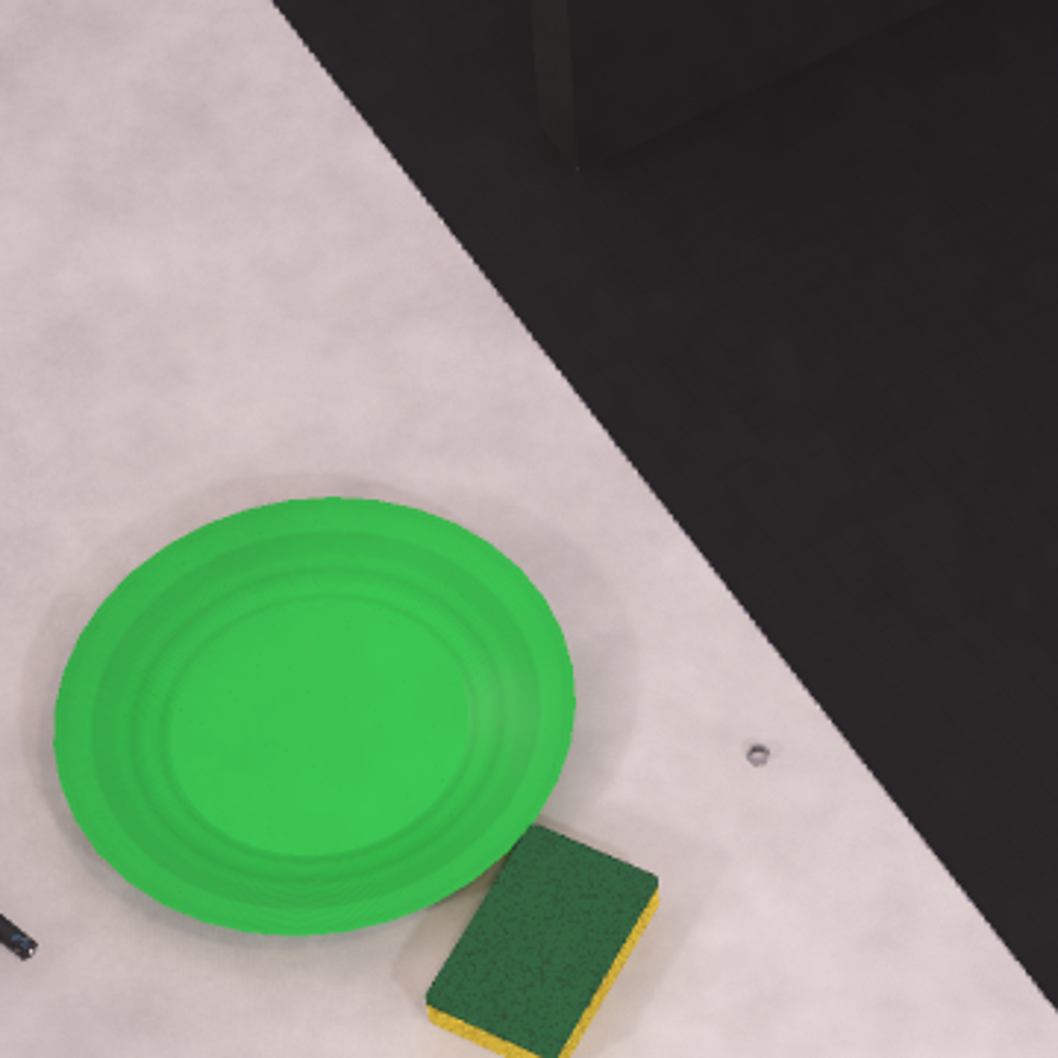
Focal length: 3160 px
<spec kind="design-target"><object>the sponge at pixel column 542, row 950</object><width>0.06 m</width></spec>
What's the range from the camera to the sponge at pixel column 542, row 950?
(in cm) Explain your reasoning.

Real size ≈ 7.1 cm
Edges: (477, 910), (609, 987)
Size in pixels = √((609 - 477)² + (987 - 910)²) = 153 px
Distance from the camera = focal length × real size / size in pixels = 3160 × 7.1 / 153 = 146.6 cm
